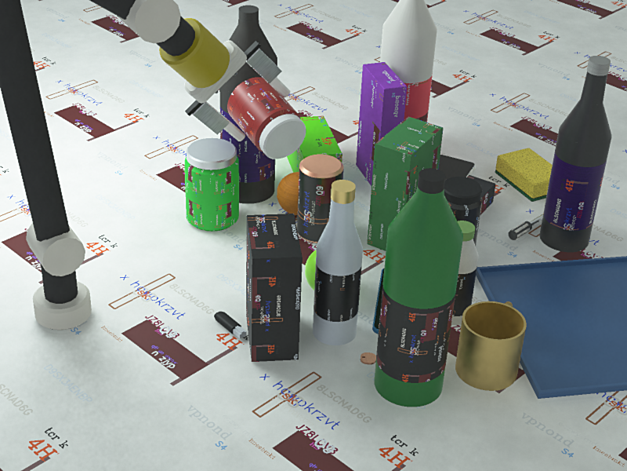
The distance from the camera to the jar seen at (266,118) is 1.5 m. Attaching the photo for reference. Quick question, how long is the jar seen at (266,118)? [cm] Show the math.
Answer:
Depth: about 150.0 cm (your figure)
Opposite edges: (239, 84), (294, 150)
Size in the image = sqrt((294 - 239)^2 + (150 - 84)^2) = 86 px
Focal length: about 1090 px
Actual size = depth * size in the image / focal length = 150.0 * 86 / 1090 = 11.8 cm
